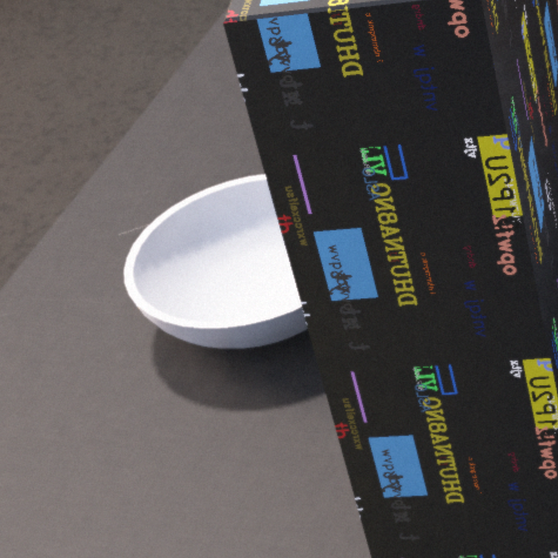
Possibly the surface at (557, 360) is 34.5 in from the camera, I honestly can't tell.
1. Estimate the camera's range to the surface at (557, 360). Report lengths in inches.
about 20.9 in
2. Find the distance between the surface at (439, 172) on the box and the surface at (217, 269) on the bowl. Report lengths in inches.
about 10.8 in
